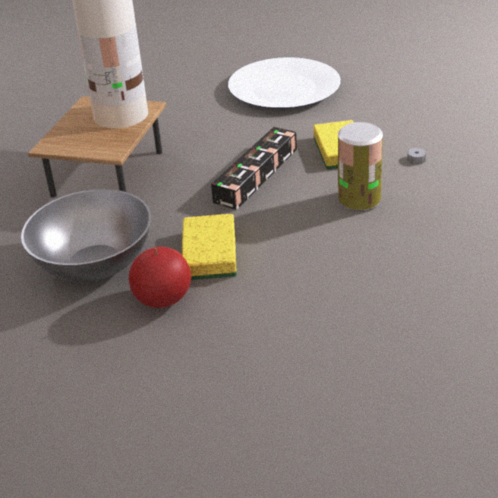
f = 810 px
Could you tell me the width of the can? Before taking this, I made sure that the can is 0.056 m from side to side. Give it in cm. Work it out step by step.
True size = 5.6 cm (from the question)
So the width is 5.6 cm.
